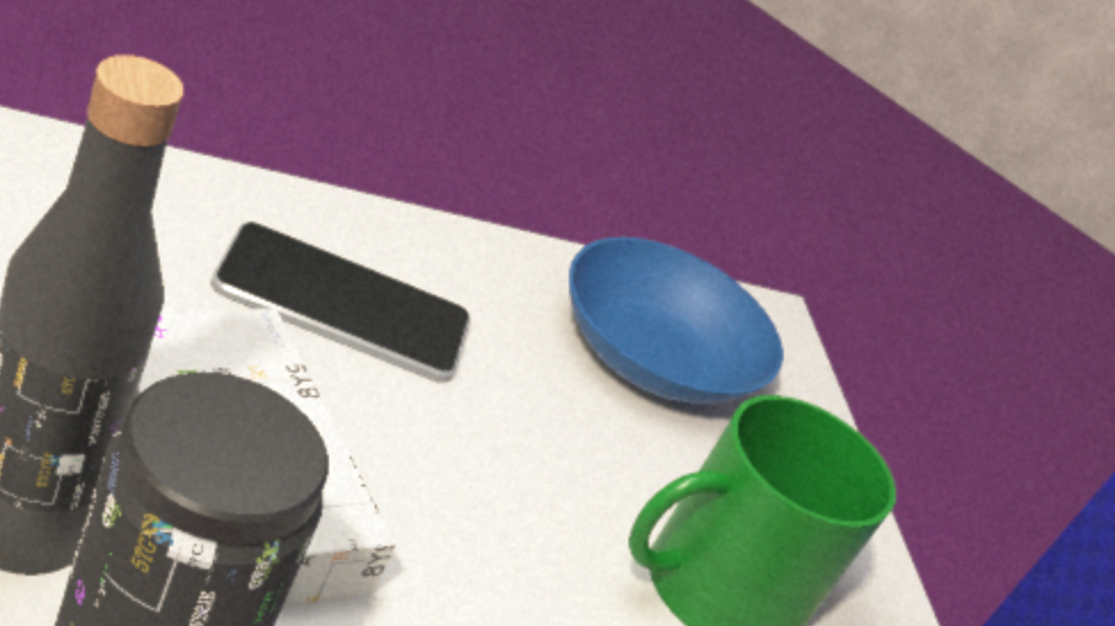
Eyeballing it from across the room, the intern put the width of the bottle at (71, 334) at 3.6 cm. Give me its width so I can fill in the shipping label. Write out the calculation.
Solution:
Distance from the camera ≈ 59.4 cm
Endpoints: (0, 298), (153, 333)
Size in the image = √((153 − 0)² + (333 − 298)²) = 157 px
Focal length ≈ 1570 px
Real size = distance from the camera × size in the image / focal length = 59.4 × 157 / 1570 = 5.9 cm
